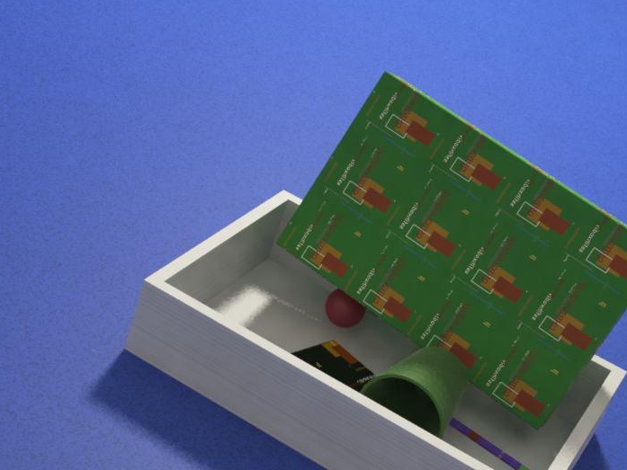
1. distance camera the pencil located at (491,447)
1.194 metres.
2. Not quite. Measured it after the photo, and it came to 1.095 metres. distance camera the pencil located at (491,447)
1.095 metres.
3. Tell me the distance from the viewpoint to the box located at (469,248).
1.115 metres.
